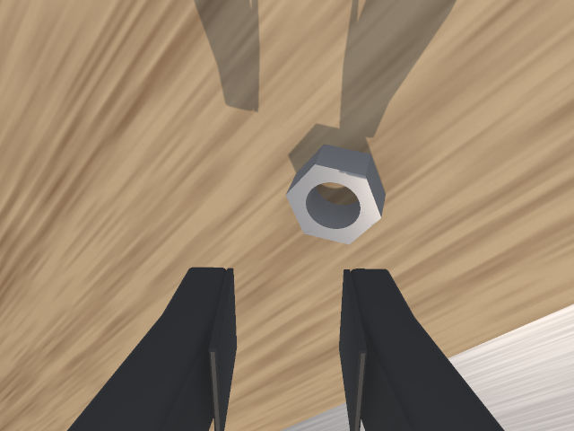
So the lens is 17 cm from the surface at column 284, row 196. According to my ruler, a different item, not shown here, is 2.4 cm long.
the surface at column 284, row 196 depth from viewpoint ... 17 cm
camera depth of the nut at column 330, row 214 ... 16.2 cm
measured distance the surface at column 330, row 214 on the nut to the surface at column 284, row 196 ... 1.8 cm
